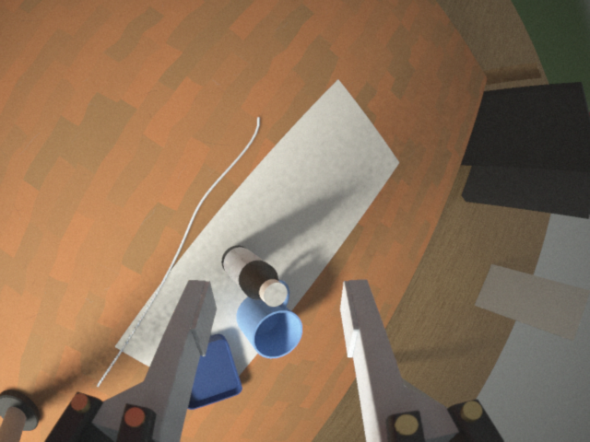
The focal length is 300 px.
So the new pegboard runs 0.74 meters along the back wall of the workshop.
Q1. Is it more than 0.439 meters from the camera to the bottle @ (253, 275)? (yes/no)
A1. No

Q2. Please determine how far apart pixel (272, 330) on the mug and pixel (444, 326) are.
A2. Around 2.441 meters

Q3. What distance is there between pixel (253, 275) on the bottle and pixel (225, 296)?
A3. Around 0.142 meters

